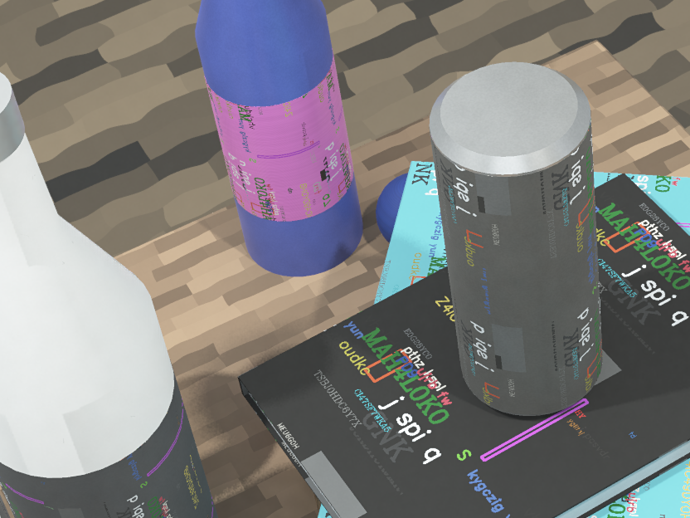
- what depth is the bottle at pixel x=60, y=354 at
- 65.9 centimeters
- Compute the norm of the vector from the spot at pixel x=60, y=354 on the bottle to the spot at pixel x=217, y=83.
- 23.9 centimeters
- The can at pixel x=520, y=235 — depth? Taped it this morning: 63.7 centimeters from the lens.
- 63.7 centimeters
